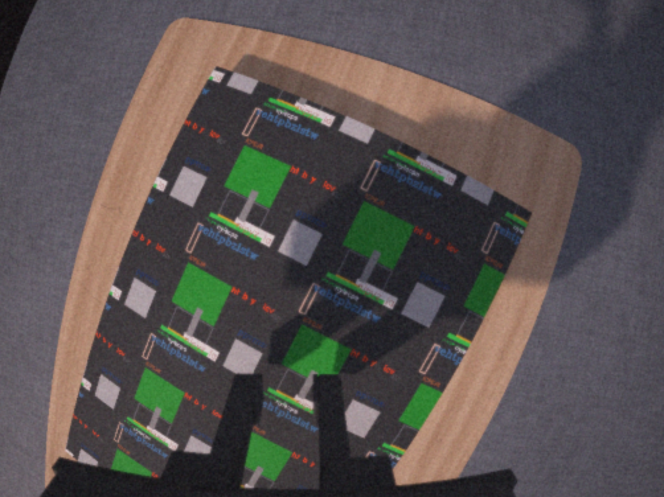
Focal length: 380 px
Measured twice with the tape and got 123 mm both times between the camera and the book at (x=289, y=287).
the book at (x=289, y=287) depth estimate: 123 mm
